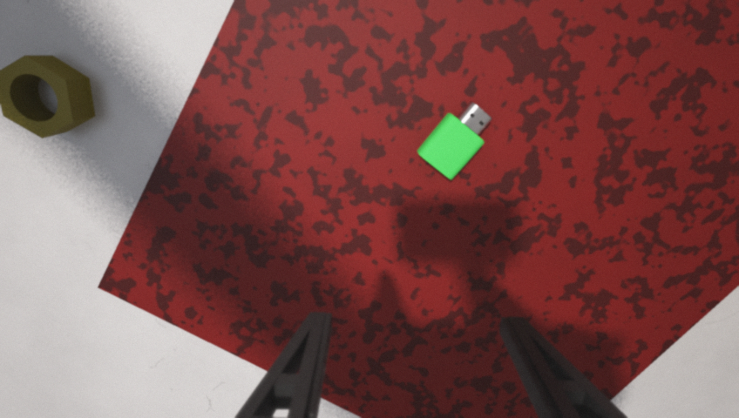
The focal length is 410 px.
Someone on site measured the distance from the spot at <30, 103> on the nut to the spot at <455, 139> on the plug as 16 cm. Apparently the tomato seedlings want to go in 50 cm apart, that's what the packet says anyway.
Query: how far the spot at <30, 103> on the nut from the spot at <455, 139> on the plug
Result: 16 cm
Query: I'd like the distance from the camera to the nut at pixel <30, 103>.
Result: ~15 cm
